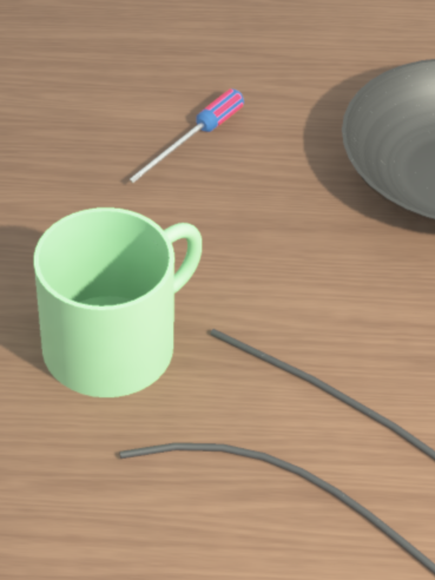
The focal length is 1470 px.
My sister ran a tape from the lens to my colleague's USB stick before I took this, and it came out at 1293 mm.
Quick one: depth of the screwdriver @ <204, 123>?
The depth is 1147 mm.

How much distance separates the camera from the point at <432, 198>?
The point at <432, 198> sits about 1109 mm away.

